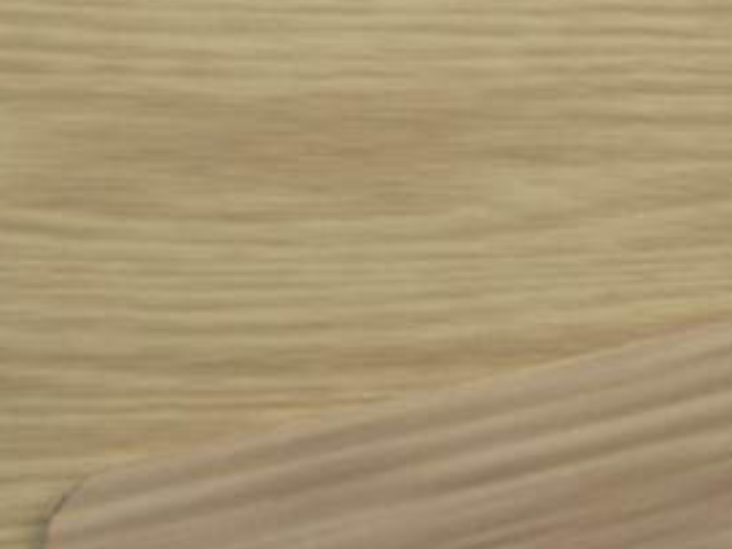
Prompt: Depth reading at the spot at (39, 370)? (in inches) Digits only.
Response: 6.3

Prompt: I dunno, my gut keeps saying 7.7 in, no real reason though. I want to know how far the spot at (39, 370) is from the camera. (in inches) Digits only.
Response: 6.3

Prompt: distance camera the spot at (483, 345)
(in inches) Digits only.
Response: 7

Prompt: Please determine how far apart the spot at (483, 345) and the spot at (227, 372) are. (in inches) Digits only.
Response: 1.5

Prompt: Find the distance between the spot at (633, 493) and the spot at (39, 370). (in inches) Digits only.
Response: 3.6

